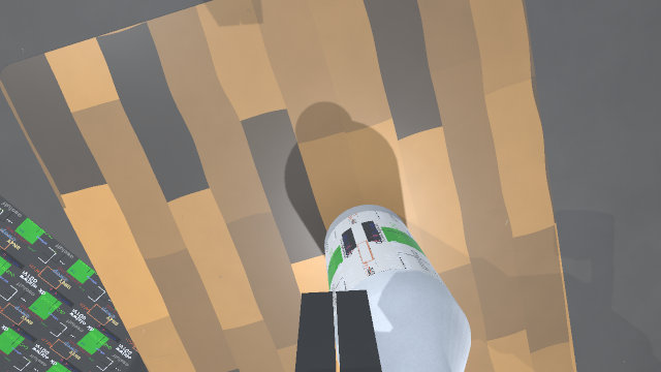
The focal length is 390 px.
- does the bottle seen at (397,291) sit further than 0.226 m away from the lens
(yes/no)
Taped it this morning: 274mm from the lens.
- yes
